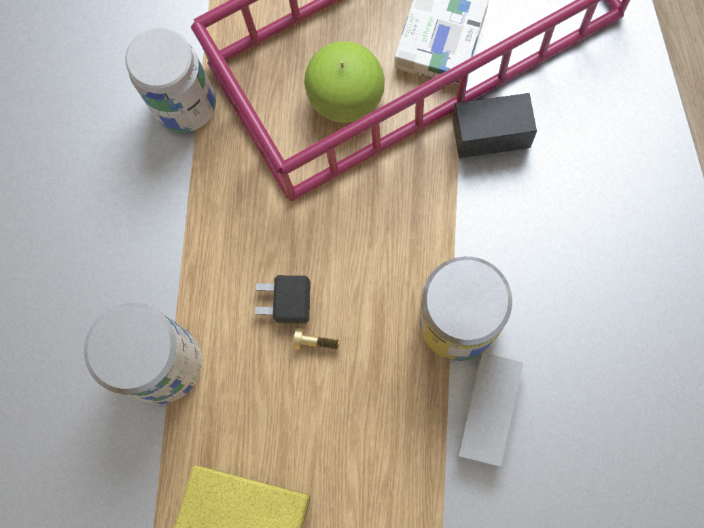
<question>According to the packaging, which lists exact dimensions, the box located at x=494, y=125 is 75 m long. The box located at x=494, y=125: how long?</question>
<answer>75 m can't be right. It looks like about 75 mm.</answer>
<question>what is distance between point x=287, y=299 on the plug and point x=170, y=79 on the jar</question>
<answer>Around 216 mm</answer>
